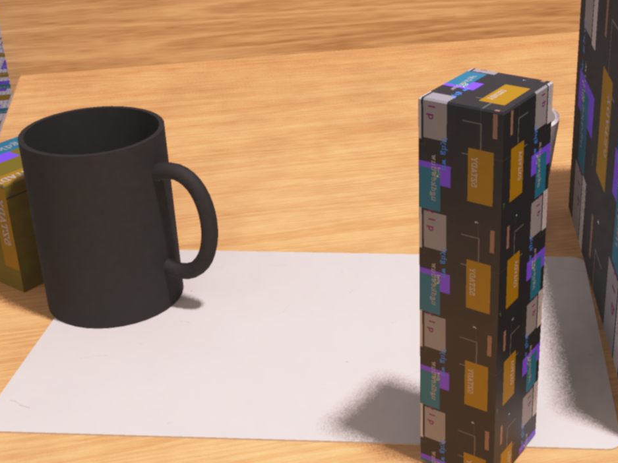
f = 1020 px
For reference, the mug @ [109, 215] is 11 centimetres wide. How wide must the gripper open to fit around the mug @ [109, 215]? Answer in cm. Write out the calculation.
Actual span ~ 11.0 cm, as given
There's nothing to calculate: the width is 11.0 cm.
